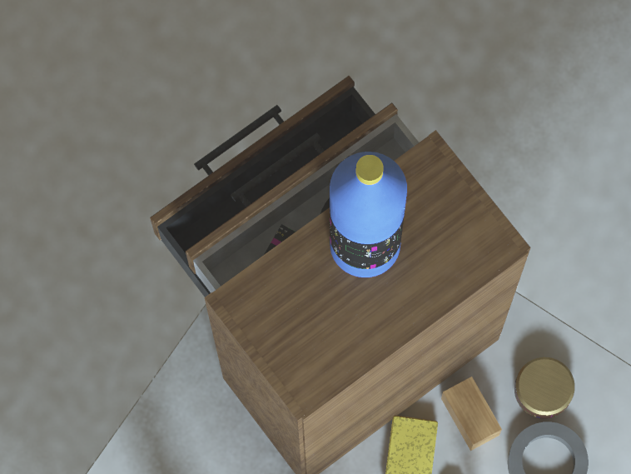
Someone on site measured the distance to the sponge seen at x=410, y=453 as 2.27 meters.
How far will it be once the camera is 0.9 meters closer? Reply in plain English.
It works out to 1.37 meters.
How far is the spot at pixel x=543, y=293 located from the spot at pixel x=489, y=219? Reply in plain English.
I get 0.95 meters.
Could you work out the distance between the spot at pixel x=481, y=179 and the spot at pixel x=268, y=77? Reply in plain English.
0.33 meters
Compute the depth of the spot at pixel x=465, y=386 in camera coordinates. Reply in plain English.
2.27 meters from the camera.
